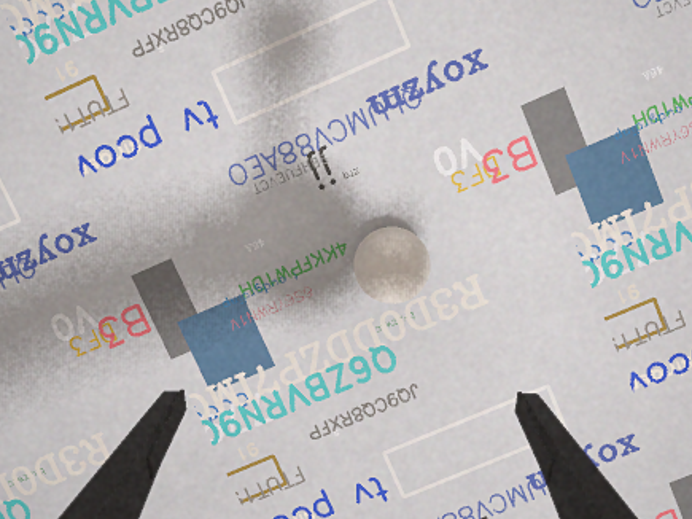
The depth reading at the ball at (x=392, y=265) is 0.25 m.
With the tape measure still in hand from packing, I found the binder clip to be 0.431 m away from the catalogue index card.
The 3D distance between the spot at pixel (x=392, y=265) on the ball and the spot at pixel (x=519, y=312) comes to 0.099 m.
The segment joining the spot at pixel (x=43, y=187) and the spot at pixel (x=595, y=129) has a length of 0.329 m.
